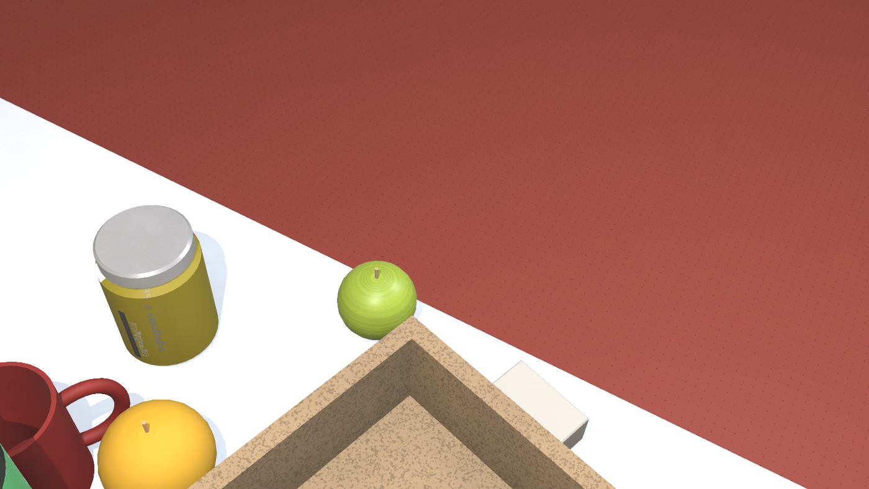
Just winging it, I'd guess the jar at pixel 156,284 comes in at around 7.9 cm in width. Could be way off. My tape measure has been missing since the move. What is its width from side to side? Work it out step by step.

Distance ≈ 59.9 cm
Edge pixels: (109, 304), (205, 265)
Apparent size = √((205 − 109)² + (304 − 265)²) = 104 px
Focal length ≈ 880 px
Real size = distance × apparent size ÷ focal length = 59.9 × 104 ÷ 880 = 7.1 cm
